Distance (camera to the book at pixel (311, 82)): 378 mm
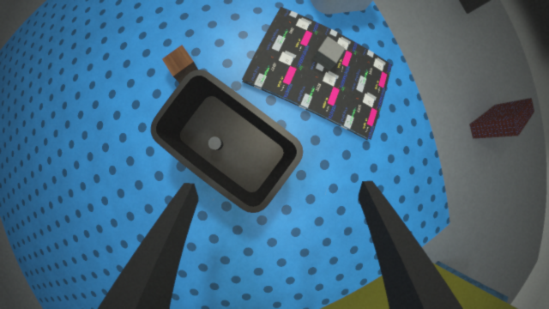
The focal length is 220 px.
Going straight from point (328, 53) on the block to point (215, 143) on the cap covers 242 mm.
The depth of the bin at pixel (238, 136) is 374 mm.
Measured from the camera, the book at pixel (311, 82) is 378 mm away.
